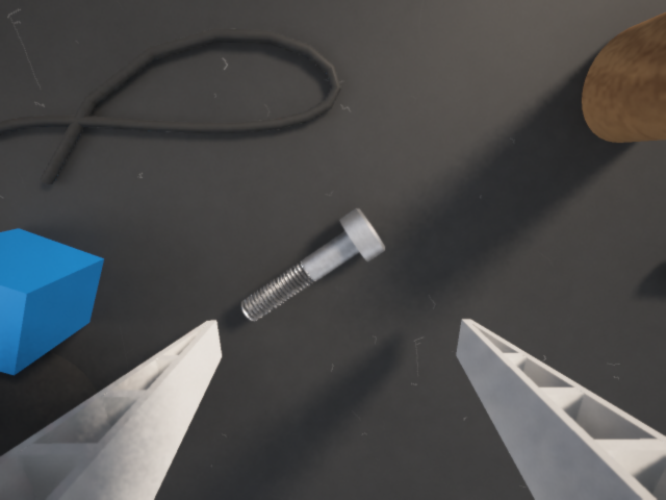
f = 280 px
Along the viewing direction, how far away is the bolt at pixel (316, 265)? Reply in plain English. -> Measured from the camera, the bolt at pixel (316, 265) is 10.3 cm away.
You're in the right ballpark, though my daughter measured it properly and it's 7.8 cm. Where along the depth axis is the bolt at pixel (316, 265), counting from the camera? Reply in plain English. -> Seen from the camera, the bolt at pixel (316, 265) lies at a depth of 7.8 cm.
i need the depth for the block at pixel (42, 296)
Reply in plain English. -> The depth of the block at pixel (42, 296) is 6.8 cm.
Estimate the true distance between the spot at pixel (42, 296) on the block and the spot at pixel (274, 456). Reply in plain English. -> The 3D distance between the spot at pixel (42, 296) on the block and the spot at pixel (274, 456) comes to 9.6 cm.
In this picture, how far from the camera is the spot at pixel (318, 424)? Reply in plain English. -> The spot at pixel (318, 424) sits 10.9 cm from the camera.
